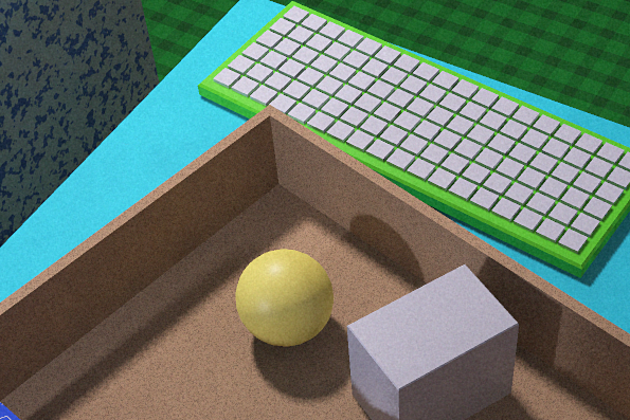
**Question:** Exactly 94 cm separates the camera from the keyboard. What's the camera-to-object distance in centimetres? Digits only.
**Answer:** 94

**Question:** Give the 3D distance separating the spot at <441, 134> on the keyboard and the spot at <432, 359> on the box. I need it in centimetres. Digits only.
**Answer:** 26.5

